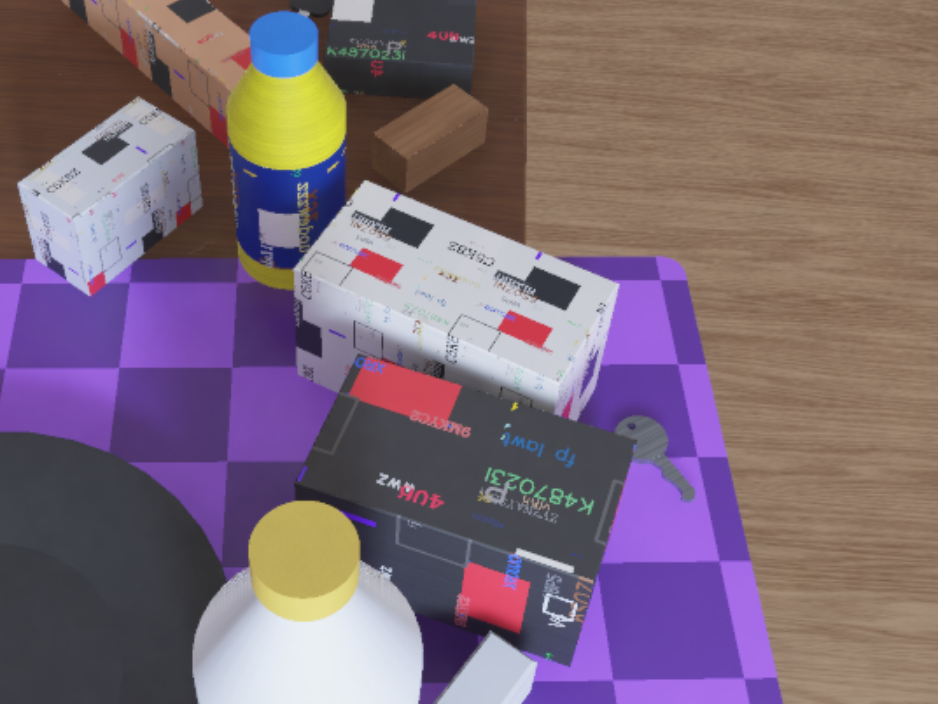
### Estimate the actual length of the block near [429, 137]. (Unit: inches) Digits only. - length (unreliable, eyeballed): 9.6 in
2.7

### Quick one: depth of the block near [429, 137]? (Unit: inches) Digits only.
29

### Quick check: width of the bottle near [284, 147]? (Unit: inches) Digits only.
2.1

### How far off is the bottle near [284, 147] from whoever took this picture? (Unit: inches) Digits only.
24.6

